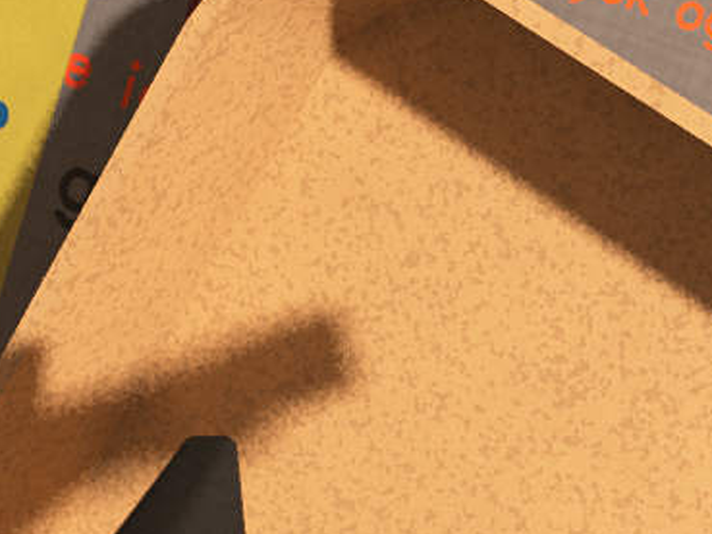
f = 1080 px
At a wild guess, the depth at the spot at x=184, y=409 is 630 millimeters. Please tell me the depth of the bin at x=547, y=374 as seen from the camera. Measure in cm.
26.4 cm
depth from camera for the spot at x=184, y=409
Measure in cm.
30.5 cm
